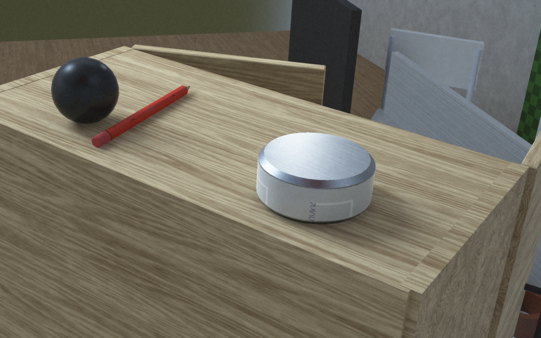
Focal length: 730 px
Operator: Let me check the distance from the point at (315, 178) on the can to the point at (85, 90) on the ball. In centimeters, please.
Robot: 22.3
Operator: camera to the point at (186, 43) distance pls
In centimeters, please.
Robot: 568.6
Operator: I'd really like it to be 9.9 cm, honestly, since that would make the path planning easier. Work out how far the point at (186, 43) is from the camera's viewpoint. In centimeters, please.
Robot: 568.6
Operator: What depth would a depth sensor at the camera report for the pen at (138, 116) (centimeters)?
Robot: 63.4
